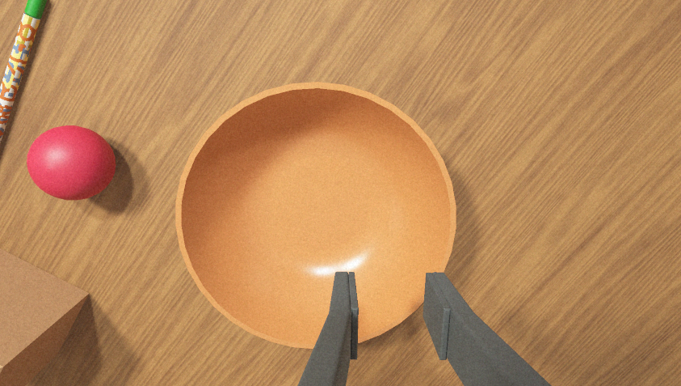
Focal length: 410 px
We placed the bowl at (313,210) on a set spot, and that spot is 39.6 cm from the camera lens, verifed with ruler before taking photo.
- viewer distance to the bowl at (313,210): 39.6 cm.
